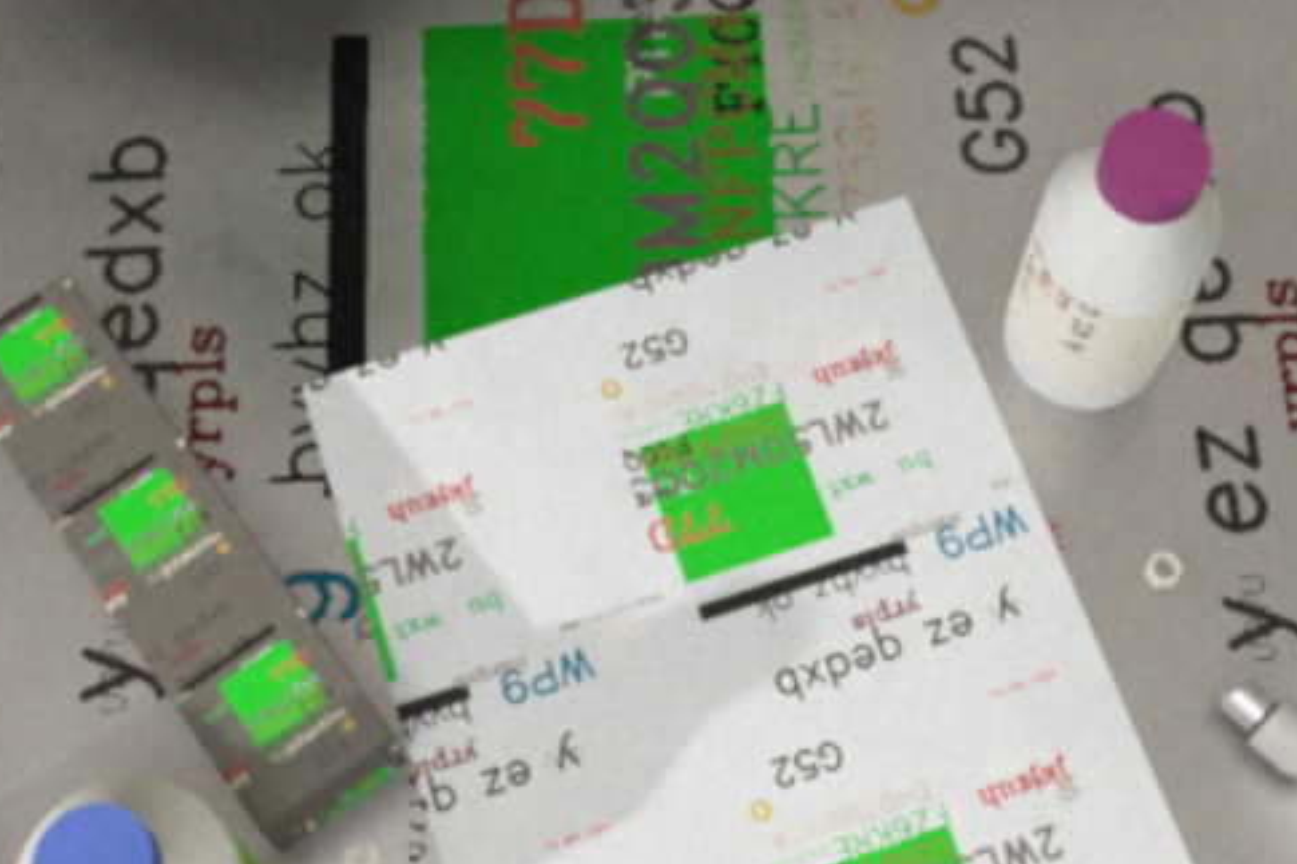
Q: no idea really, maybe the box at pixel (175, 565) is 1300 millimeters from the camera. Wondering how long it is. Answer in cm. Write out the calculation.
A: Depth ≈ 70.1 cm
Edges: (8, 311), (341, 805)
Apparent span = √((341 - 8)² + (805 - 311)²) = 596 px
Focal length ≈ 2320 px
Real span = depth × apparent span / focal length = 70.1 × 596 / 2320 = 18.0 cm
